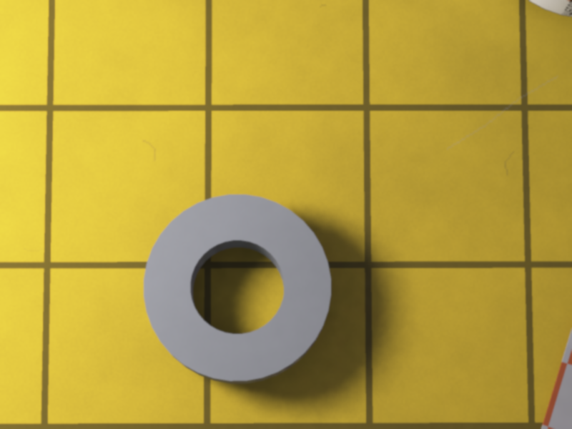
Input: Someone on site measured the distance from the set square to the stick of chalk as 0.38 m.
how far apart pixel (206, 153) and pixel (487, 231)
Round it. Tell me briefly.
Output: Measured point to point, pixel (206, 153) and pixel (487, 231) are 0.1 m apart.
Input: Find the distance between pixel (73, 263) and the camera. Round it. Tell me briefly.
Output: Pixel (73, 263) sits 0.6 m from the camera.
